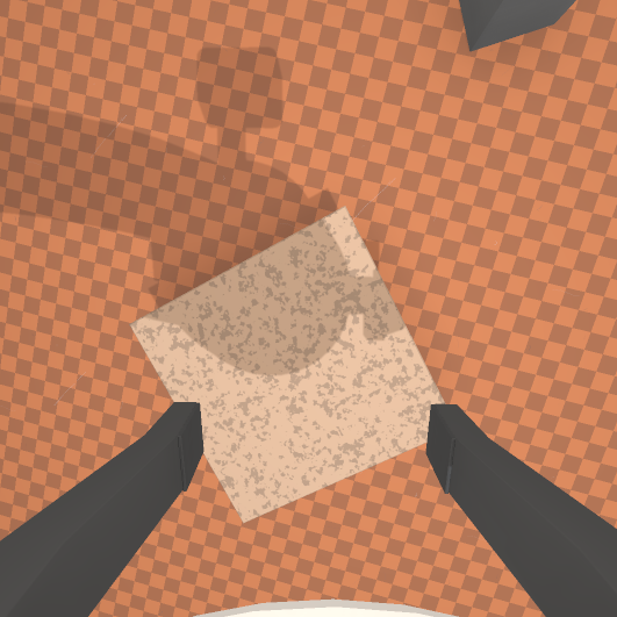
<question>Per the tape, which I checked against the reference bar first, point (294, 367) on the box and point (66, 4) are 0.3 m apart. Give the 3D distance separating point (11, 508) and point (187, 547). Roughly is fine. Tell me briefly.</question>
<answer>It comes to 0.16 m.</answer>
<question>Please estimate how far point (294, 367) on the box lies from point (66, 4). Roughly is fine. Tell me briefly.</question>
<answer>It comes to 0.3 m.</answer>
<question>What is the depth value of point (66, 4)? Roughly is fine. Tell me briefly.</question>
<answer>That's 0.26 m.</answer>
